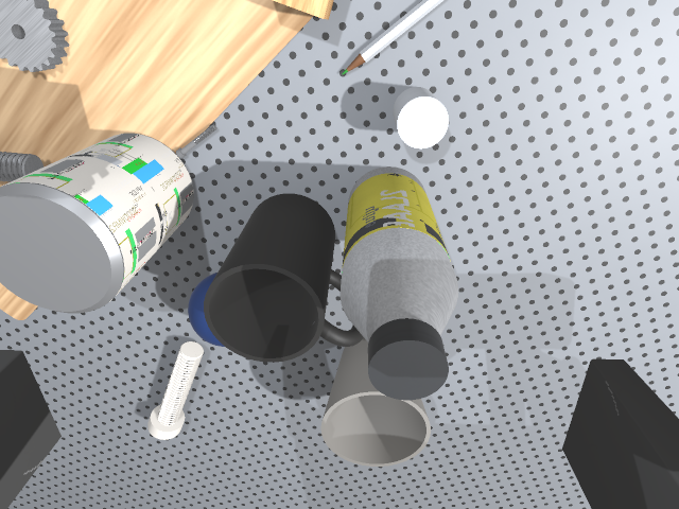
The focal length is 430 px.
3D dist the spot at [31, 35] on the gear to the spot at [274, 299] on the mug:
0.216m.
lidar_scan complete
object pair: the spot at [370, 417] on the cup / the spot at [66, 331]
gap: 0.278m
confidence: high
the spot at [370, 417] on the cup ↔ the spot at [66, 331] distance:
0.278m.
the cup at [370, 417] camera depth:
0.356m.
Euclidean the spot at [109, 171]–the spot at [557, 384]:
0.385m.
